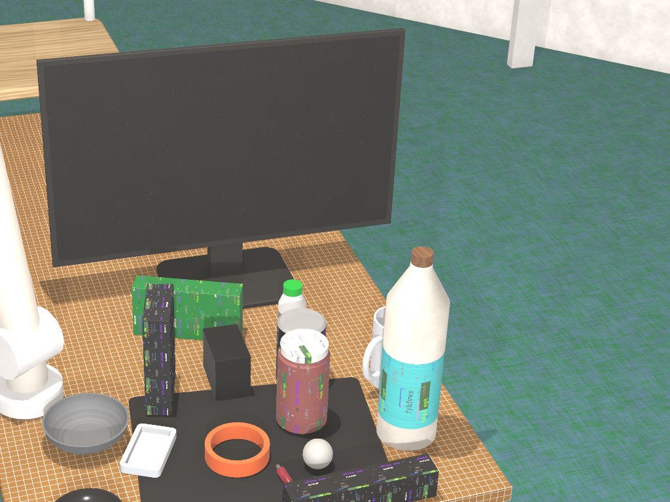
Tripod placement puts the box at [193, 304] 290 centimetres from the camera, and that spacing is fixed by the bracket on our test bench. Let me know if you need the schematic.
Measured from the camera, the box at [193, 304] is 290 centimetres away.
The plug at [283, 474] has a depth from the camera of 256 centimetres.
